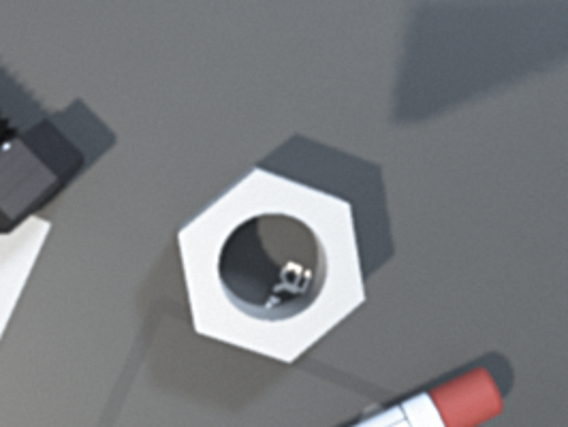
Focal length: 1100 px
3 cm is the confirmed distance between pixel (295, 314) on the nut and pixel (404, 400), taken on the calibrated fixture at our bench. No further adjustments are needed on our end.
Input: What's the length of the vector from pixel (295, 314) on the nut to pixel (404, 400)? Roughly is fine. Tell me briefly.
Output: The answer is 3 cm.
